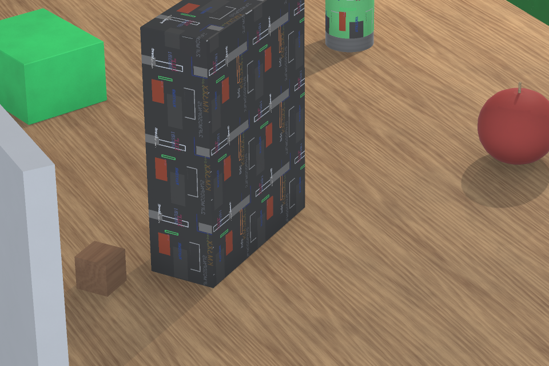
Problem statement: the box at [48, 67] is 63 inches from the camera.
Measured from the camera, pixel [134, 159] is 61 inches away.
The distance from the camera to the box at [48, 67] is 63 inches.
